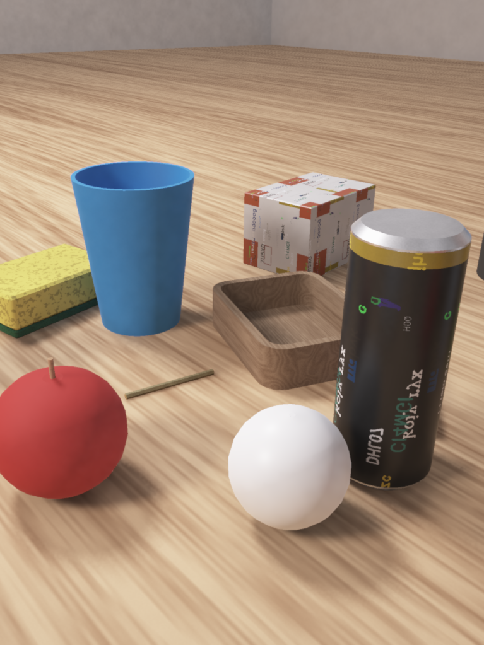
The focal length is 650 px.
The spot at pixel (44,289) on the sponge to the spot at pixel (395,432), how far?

That's roughly 286mm.

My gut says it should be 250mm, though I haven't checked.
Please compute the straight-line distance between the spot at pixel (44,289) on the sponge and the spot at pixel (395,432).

About 286mm, straight-line.

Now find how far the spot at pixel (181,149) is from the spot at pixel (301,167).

Approximately 227mm.

